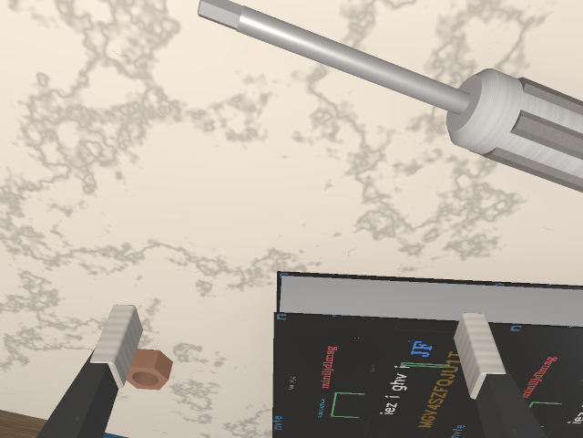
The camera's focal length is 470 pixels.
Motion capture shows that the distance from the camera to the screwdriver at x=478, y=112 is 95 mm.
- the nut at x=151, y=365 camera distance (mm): 175
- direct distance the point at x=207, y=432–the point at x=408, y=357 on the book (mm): 122
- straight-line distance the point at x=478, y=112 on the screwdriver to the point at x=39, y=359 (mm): 184
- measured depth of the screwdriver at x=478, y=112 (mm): 95
